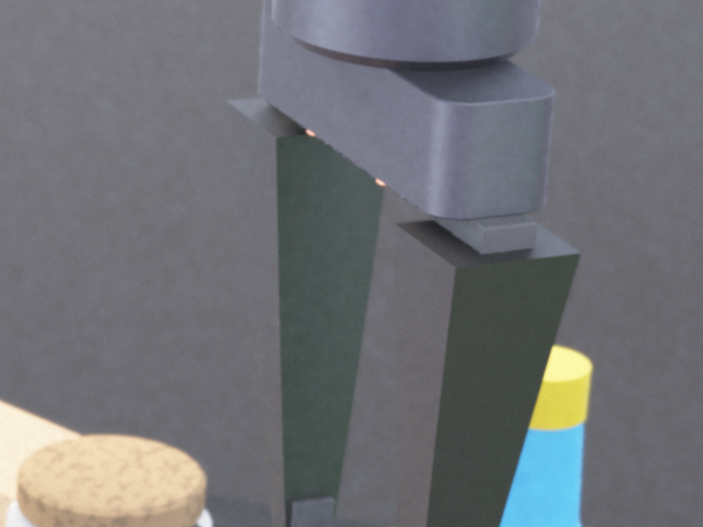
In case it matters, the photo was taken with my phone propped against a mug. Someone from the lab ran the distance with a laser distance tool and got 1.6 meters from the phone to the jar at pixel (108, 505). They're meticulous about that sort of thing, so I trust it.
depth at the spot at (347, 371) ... 1.004 meters
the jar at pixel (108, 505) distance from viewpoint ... 1.6 meters
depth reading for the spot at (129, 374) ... 2.31 meters
